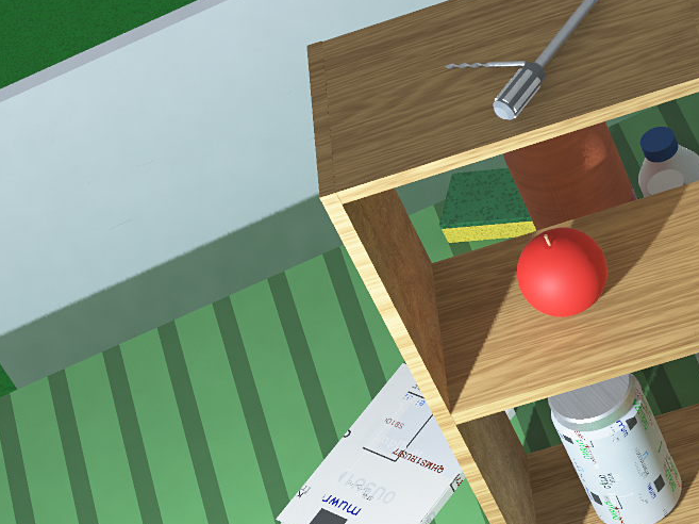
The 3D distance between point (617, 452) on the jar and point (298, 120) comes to 0.7 metres.
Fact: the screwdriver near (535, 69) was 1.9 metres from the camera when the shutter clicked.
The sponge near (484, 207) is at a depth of 2.6 metres.
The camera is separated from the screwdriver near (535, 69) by 1.9 metres.
